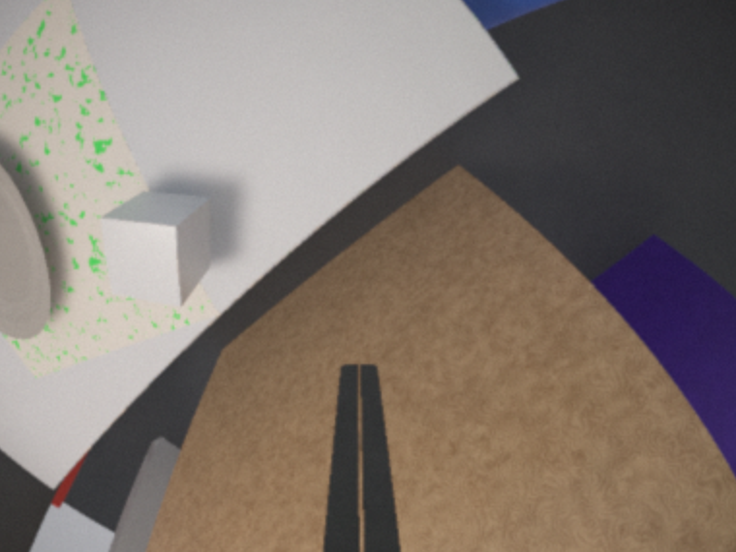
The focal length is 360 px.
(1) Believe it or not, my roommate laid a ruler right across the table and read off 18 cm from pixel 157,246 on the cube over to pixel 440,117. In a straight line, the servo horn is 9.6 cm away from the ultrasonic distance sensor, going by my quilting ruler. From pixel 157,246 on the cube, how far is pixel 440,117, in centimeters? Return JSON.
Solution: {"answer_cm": 18}
